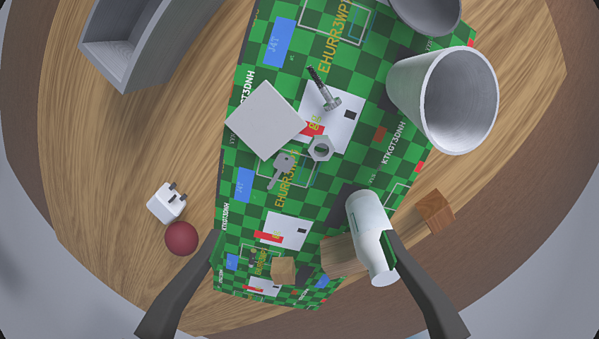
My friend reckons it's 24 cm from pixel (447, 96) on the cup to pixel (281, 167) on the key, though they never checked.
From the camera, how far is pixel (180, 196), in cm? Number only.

27.2

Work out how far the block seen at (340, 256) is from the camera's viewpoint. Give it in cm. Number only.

26.4

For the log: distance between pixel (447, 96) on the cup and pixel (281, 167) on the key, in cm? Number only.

20

